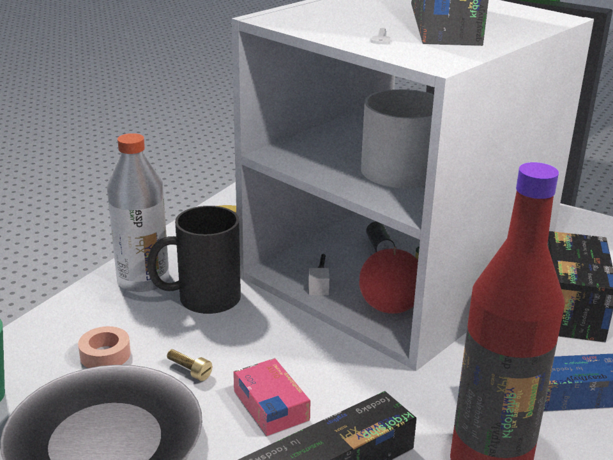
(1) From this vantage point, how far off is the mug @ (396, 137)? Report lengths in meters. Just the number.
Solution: 0.89
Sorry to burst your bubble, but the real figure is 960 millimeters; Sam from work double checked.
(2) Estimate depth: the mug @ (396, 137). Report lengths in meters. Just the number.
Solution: 0.96
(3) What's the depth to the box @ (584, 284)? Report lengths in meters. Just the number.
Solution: 1.005
